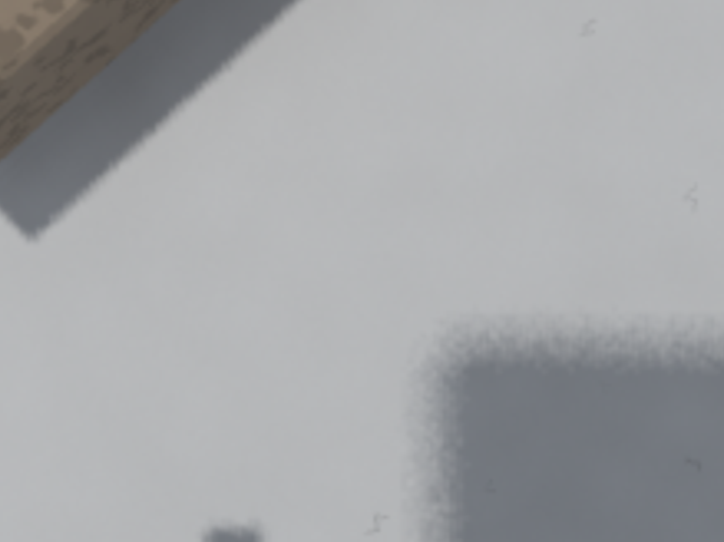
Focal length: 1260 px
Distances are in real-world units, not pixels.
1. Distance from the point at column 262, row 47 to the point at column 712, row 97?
Straight line: 2 in.
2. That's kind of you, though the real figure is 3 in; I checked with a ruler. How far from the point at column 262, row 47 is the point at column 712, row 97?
You said it's 3 in.
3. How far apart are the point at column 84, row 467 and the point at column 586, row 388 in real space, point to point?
3 in
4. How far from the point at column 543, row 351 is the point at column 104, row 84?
It comes to 3 in.
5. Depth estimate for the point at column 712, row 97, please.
Depth: 8 in.
